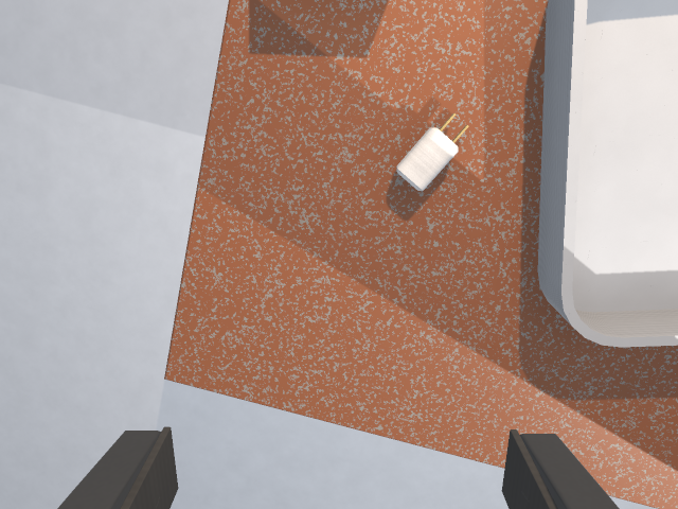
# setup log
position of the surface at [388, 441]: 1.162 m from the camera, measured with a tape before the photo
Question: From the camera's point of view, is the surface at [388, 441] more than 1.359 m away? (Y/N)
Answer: N

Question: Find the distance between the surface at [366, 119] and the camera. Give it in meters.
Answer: 0.295

